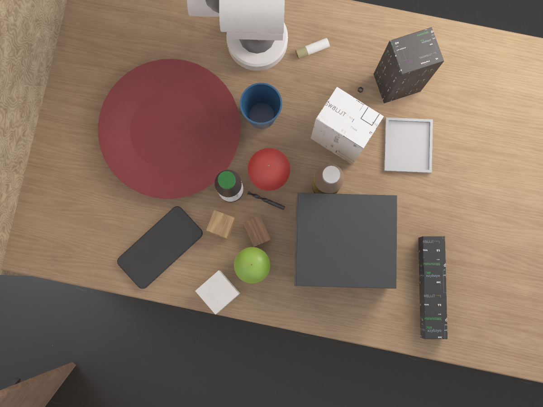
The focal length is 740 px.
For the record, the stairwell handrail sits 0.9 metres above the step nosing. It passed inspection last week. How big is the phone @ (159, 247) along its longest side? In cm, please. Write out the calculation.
Distance ≈ 138.4 cm
Edge pixels: (128, 276), (191, 218)
Span in pixels = √((191 − 128)² + (276 − 218)²) = 86 px
True span = distance × span in pixels ÷ focal length = 138.4 × 86 ÷ 740 = 16.1 cm
